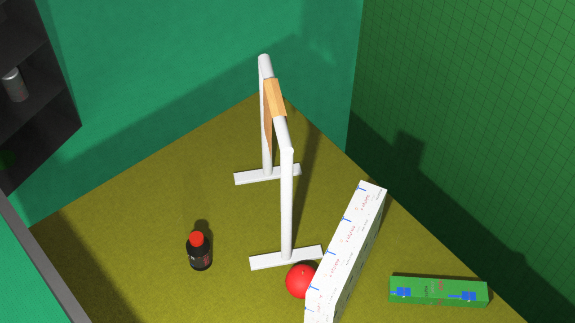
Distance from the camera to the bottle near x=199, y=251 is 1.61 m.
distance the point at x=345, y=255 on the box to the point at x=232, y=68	1.91 m
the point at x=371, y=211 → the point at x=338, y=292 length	0.22 m
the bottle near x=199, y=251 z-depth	1.61 m
